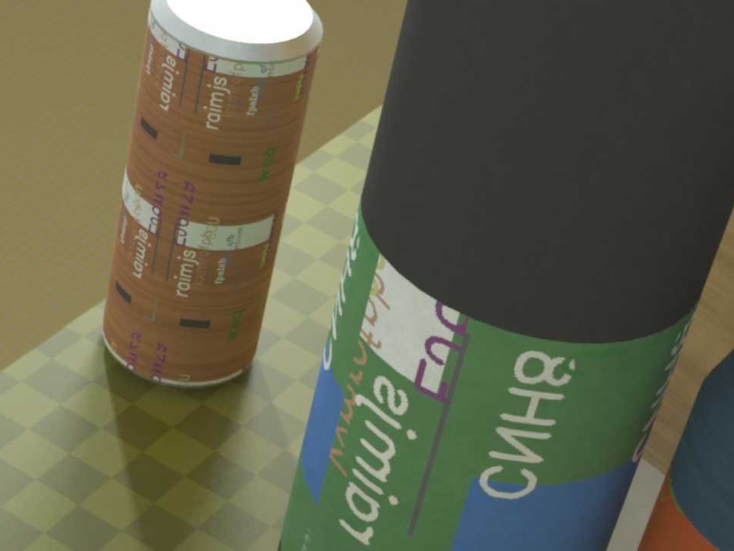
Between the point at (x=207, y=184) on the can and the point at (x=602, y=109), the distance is 21.1 centimeters.
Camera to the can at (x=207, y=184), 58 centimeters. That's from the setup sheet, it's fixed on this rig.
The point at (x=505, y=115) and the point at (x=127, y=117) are 203.1 centimeters apart.
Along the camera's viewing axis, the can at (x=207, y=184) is 58 centimeters out.
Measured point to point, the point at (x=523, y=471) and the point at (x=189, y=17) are 18.4 centimeters apart.
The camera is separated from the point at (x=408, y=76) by 42.6 centimeters.
